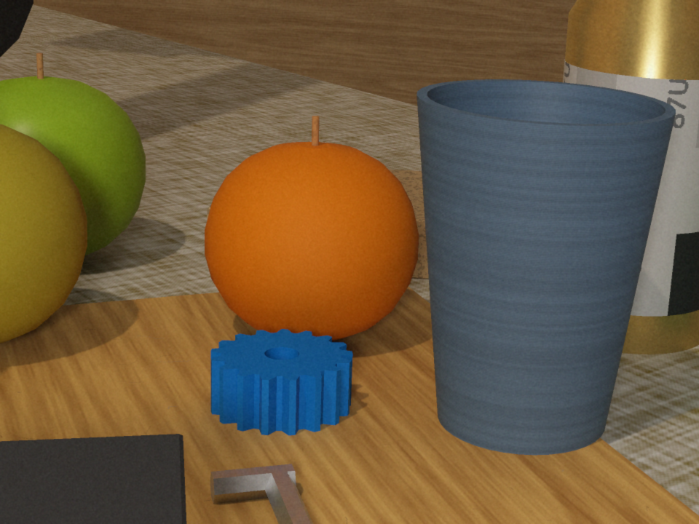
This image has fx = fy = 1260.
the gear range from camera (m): 0.374
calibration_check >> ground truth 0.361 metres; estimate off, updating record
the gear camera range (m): 0.361
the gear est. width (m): 0.041
